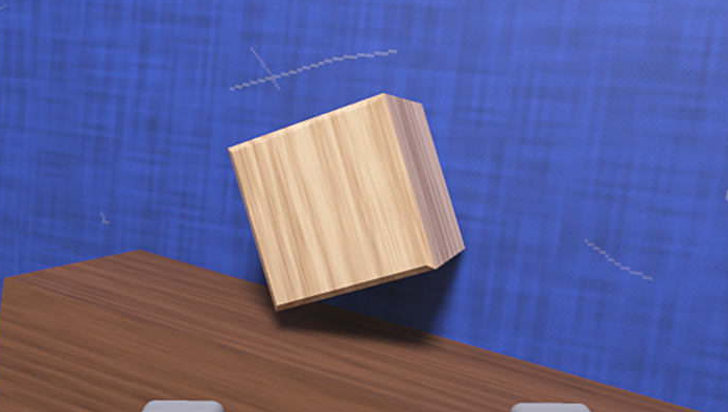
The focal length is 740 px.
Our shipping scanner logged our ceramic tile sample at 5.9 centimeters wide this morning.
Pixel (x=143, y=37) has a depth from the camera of 16.4 centimeters.
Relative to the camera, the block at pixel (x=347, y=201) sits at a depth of 12.1 centimeters.
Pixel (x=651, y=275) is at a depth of 13.5 centimeters.
